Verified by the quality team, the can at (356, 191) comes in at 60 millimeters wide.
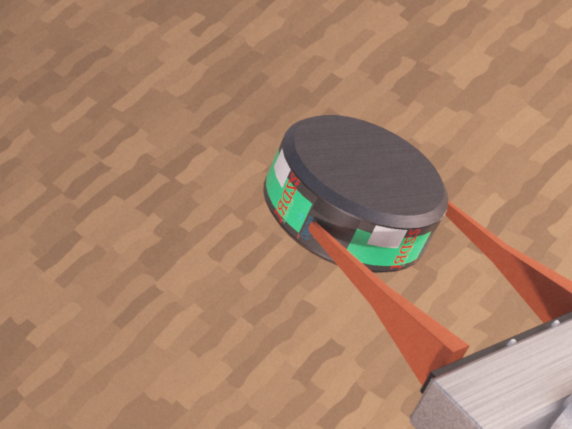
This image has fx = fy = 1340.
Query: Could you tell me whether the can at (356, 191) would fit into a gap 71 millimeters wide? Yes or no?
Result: Yes.
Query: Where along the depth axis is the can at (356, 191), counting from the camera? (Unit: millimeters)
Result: 448 millimeters.
